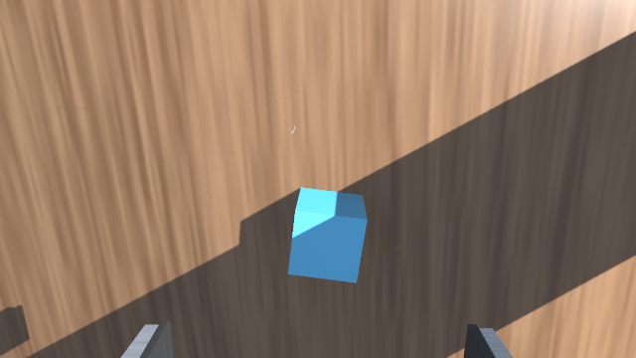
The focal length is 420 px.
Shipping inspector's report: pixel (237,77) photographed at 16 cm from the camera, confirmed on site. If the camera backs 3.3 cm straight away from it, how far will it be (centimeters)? That comes to 19.3 cm.
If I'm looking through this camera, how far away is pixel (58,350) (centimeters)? The camera is 20.2 cm from pixel (58,350).
